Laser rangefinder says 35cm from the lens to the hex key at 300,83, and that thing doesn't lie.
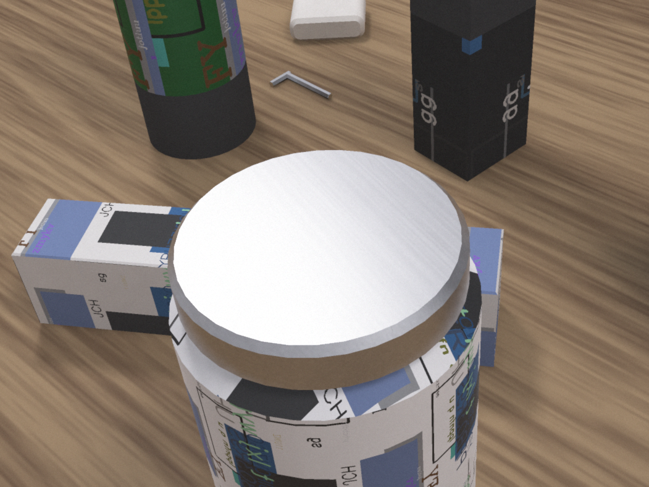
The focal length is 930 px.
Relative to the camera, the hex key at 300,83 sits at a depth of 35cm.
